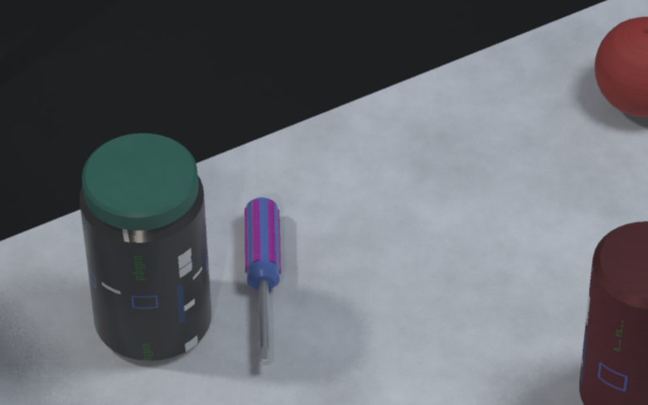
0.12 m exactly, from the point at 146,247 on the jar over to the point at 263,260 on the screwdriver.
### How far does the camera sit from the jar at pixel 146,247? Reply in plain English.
Relative to the camera, the jar at pixel 146,247 sits at a depth of 1.36 m.

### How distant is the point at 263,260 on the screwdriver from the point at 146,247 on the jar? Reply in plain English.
In the real scene, the point at 146,247 on the jar and the point at 263,260 on the screwdriver are separated by 0.12 m, point to point.

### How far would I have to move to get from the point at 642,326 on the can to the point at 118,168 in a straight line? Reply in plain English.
As the crow flies, the point at 642,326 on the can to the point at 118,168 is 0.29 m.

